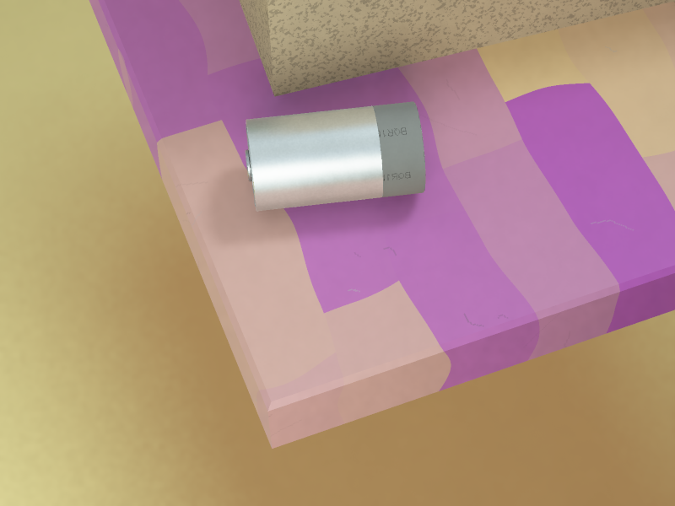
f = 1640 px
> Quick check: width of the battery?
About 3.2 centimetres
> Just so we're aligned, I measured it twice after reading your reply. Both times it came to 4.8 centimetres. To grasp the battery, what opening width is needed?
4.8 centimetres
